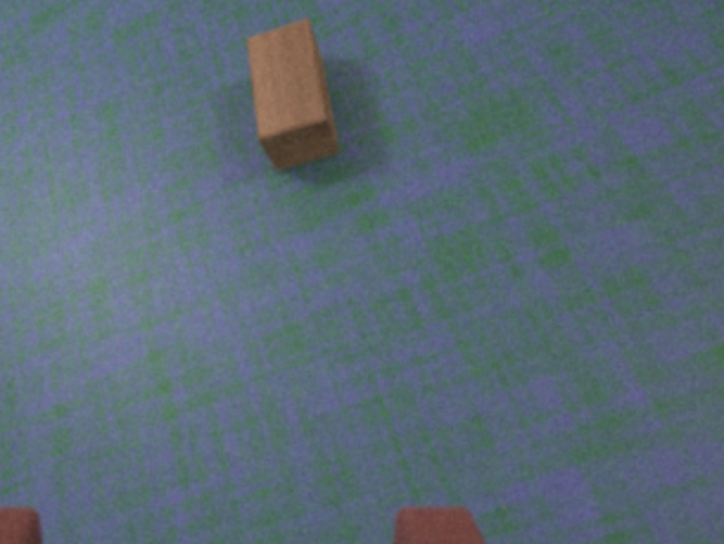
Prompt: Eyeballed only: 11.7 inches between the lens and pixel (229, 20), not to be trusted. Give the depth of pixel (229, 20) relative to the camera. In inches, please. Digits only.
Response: 14.6

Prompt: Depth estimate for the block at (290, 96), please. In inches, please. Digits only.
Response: 12

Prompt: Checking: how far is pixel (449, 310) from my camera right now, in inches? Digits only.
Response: 11.1

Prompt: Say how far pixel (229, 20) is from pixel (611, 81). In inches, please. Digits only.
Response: 7.8

